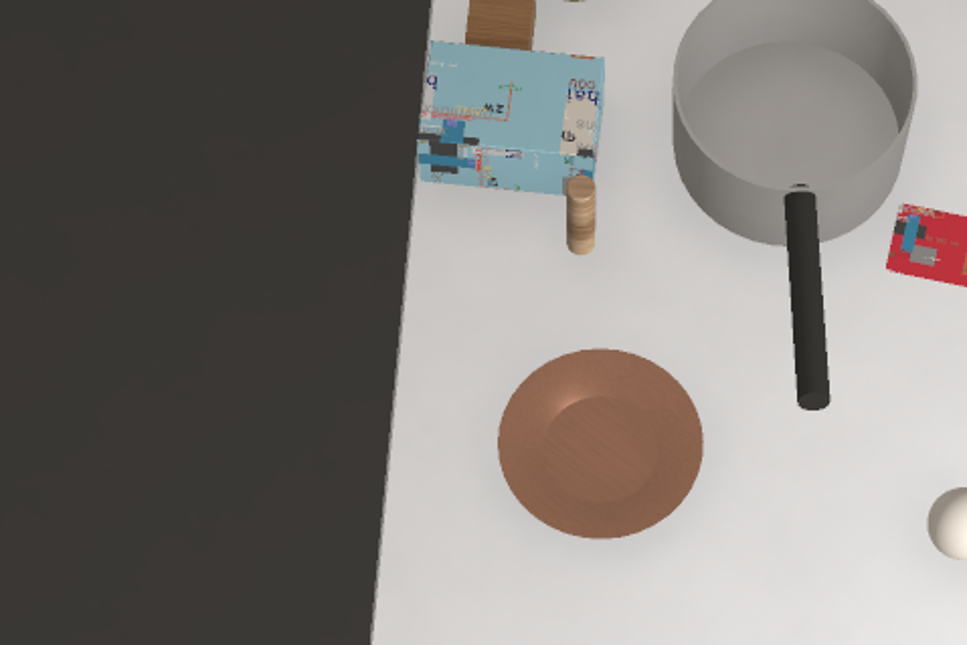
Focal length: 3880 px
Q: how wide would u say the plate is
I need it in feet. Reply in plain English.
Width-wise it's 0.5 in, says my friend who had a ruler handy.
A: 0.5 in can't be right. It looks like about 0.5ft.
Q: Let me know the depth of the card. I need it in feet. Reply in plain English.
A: 9ft or so.
